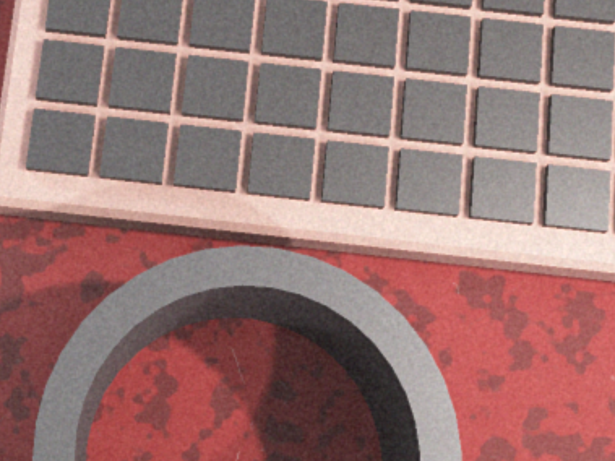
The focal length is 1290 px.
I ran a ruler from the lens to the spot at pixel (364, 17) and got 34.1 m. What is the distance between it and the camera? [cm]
I think there's been a mix-up: it looks like 34.1 cm, not 34.1 m.
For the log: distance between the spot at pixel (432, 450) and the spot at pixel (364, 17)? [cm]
About 11.8 cm.
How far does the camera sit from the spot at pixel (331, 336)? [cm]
I'd estimate 31.8 cm.
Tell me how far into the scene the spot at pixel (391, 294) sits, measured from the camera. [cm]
Maybe 34.3 cm.
